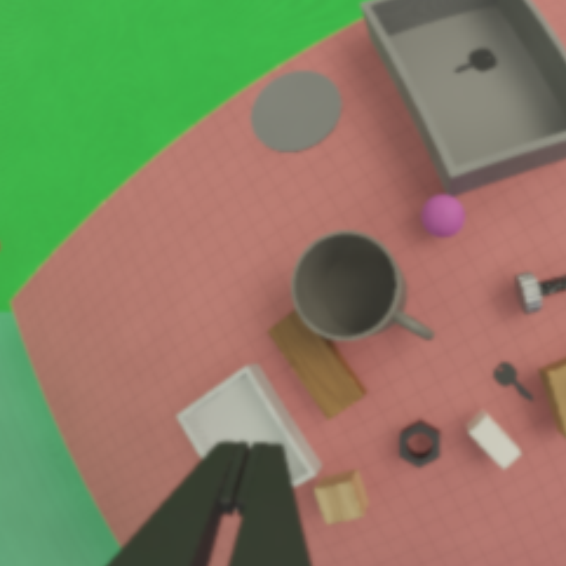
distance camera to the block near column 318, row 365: 16 inches
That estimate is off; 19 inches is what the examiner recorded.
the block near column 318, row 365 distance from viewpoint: 19 inches
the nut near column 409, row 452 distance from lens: 18 inches
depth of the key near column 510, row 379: 17 inches
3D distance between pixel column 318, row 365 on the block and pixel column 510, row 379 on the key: 9 inches
